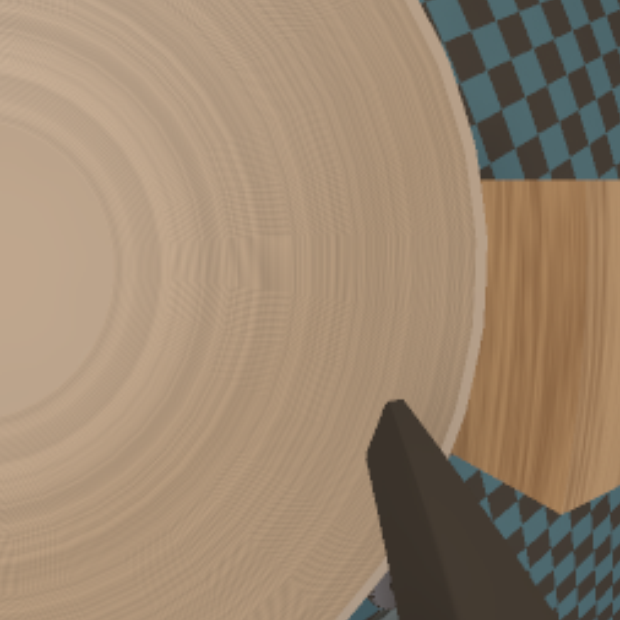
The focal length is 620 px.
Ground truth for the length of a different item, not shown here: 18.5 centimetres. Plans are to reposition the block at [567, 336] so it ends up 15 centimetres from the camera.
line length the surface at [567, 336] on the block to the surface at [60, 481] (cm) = 14.1
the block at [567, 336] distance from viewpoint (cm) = 16.3
